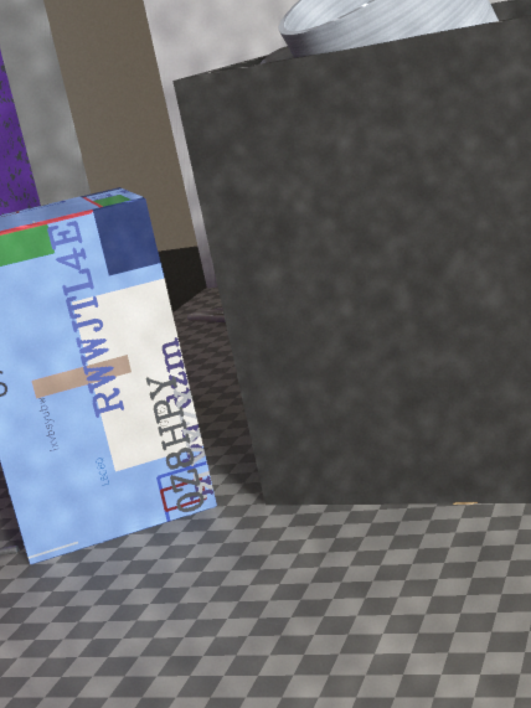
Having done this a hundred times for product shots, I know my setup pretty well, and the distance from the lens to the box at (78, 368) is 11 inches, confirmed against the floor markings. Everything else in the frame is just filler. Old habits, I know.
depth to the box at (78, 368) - 11 inches
